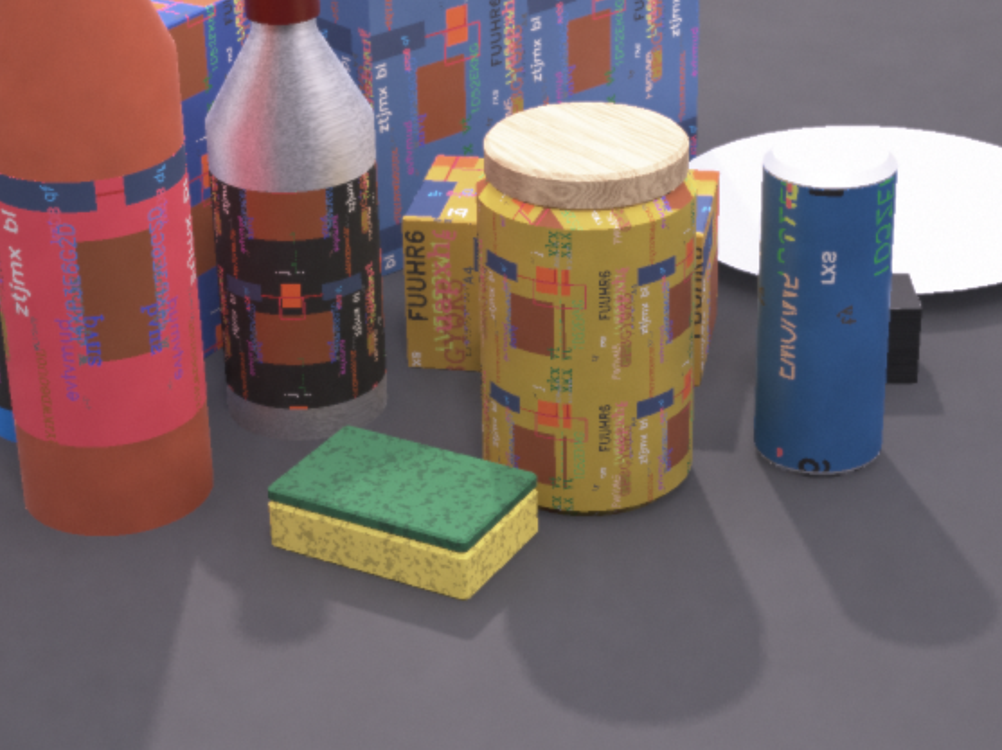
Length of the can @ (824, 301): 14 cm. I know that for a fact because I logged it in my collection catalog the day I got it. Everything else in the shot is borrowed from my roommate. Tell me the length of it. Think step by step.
Real span = 14.0 cm (your figure)
So the length is 14.0 cm.
